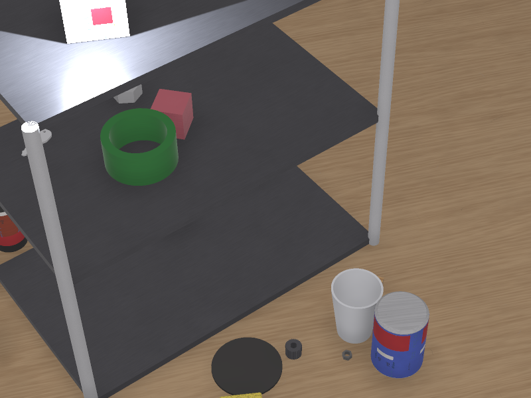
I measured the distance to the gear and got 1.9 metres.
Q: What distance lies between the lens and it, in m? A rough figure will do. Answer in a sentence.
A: Seen from the camera, the gear lies at a depth of 1.9 metres.
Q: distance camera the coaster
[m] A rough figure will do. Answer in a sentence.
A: The z-distance from the camera to the coaster is 1.9 metres.
